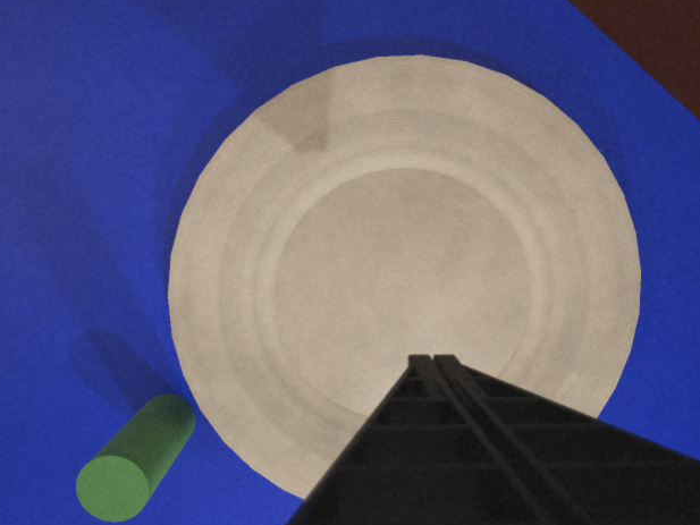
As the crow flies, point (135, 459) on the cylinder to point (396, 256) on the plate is 16.5 centimeters.
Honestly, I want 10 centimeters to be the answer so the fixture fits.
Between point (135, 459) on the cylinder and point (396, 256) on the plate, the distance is 16.5 centimeters.
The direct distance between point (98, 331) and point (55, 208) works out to 7.5 centimeters.
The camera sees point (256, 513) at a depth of 25.5 centimeters.
